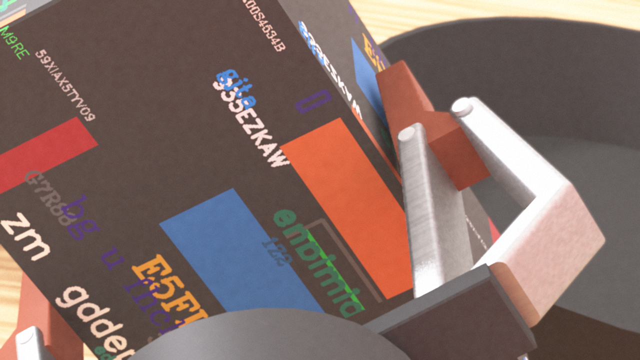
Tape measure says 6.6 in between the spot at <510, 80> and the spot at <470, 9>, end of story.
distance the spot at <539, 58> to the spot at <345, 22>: 16.2 in.
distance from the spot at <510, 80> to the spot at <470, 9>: 6.6 in.
